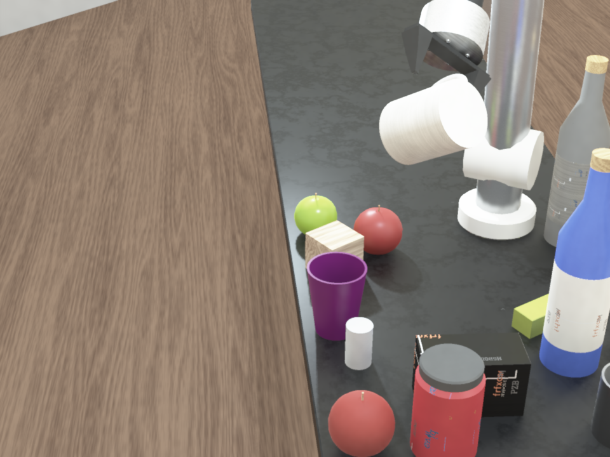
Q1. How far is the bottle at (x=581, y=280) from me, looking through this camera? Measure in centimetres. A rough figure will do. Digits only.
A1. 118

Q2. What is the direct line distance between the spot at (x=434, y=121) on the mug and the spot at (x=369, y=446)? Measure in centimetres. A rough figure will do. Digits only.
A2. 37

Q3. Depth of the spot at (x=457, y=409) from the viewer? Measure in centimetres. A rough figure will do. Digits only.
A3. 105

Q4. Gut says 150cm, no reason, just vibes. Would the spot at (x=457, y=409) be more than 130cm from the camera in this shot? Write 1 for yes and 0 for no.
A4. 0

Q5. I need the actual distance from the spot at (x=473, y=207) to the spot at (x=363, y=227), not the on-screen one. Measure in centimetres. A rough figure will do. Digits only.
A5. 21

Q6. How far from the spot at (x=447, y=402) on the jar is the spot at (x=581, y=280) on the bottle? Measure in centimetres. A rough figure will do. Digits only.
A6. 25

